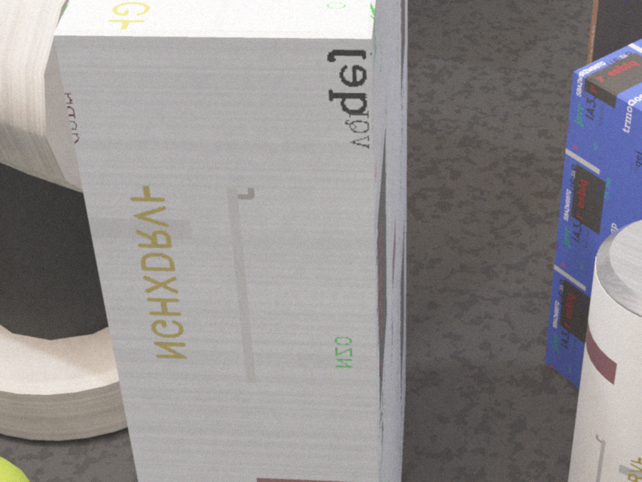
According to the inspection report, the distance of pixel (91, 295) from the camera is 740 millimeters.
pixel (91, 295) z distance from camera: 740 millimeters
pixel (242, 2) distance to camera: 327 millimeters
